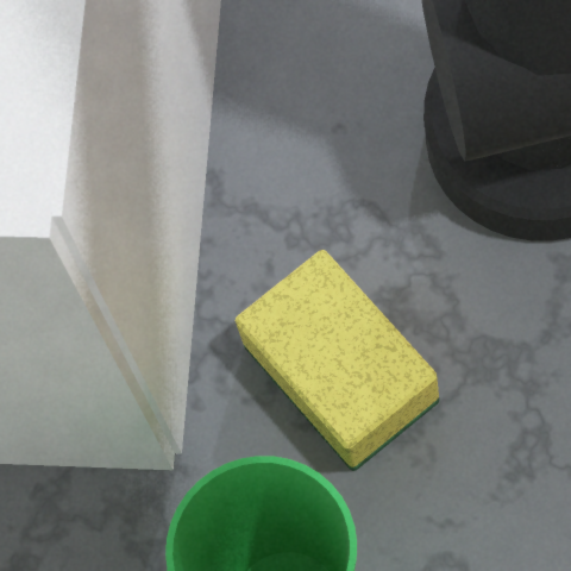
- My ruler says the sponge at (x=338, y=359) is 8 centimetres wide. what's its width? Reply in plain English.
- The sponge at (x=338, y=359) has a width of 8 centimetres.
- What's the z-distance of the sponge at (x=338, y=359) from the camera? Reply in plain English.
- The range from the camera to the sponge at (x=338, y=359) is 139.7 centimetres.
